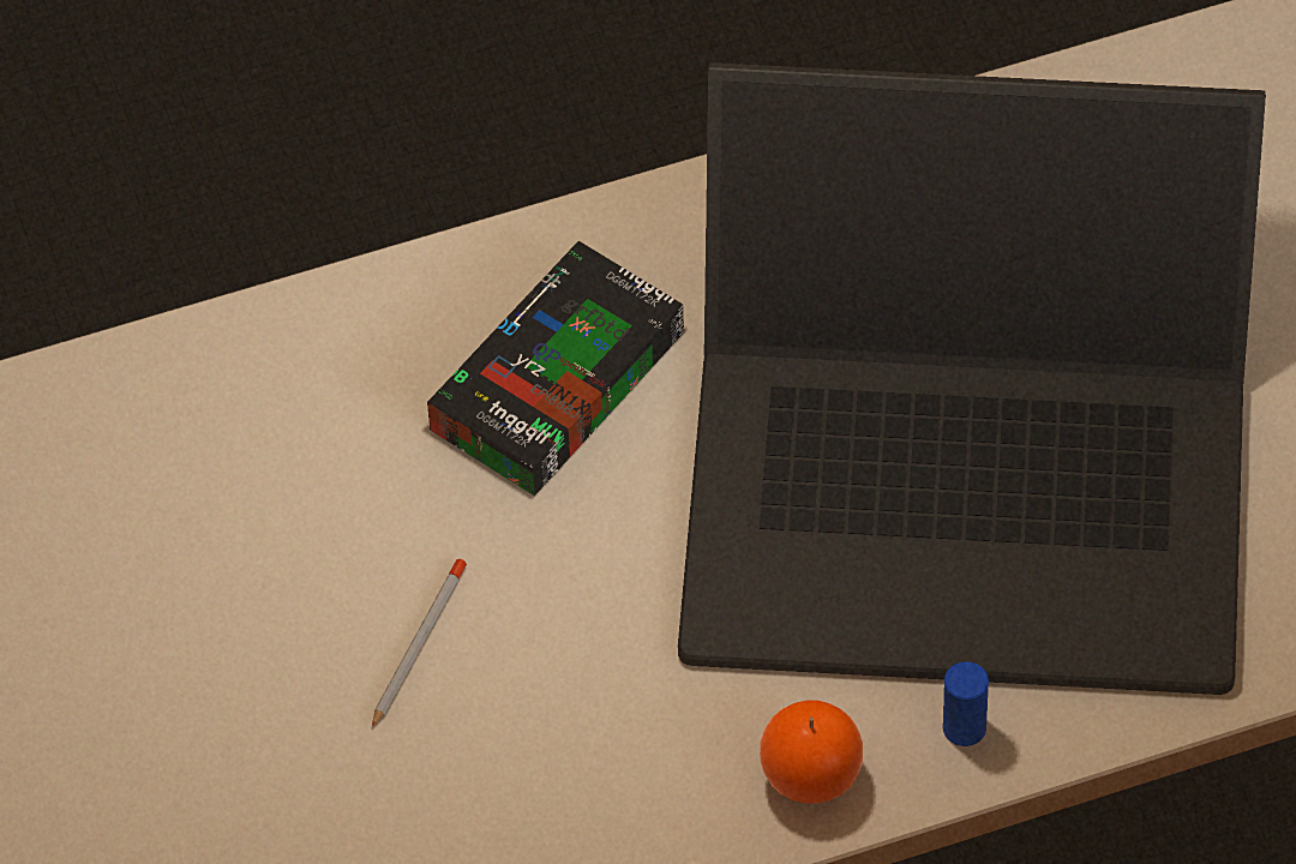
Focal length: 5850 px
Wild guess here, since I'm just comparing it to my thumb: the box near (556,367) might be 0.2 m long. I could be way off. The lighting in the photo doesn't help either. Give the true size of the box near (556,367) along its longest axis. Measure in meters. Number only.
0.17
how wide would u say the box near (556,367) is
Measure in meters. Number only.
0.09
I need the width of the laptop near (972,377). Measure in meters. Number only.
0.35
